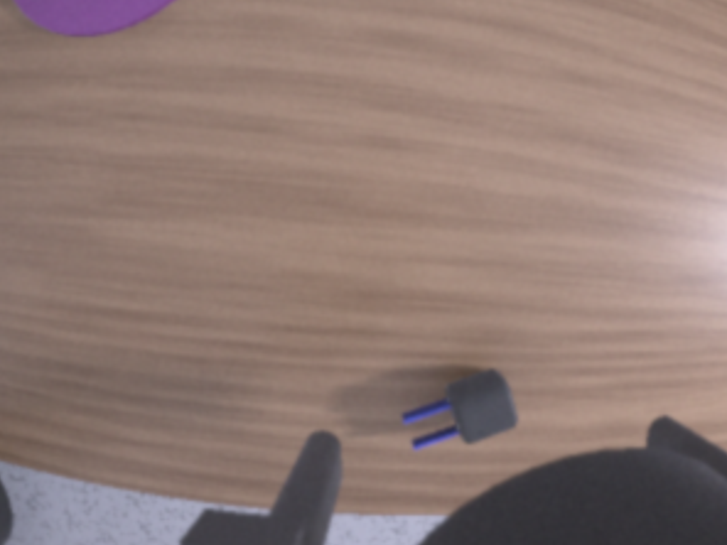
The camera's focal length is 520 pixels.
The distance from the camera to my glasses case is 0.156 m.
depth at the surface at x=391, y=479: 0.21 m
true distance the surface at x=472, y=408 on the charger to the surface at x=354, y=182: 0.093 m
